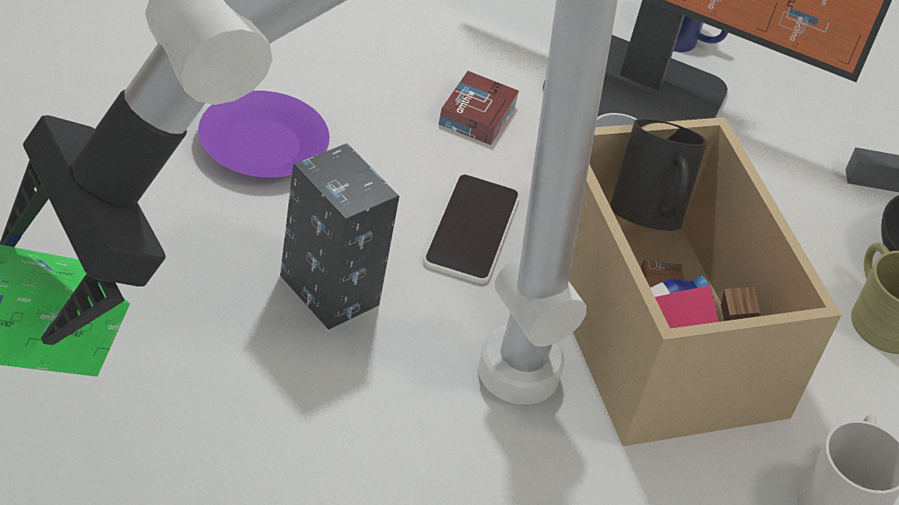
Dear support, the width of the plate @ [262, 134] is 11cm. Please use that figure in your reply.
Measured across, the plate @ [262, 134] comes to 11cm.
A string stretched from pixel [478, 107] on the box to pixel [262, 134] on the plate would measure 20cm.
